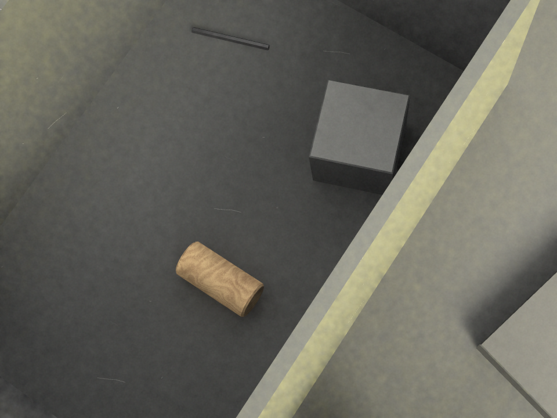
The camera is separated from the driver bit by 70.7 cm.
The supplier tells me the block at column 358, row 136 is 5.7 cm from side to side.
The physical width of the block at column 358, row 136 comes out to 5.7 cm.
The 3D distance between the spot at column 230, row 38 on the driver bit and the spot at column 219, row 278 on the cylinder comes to 18.6 cm.
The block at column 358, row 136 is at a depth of 62.4 cm.
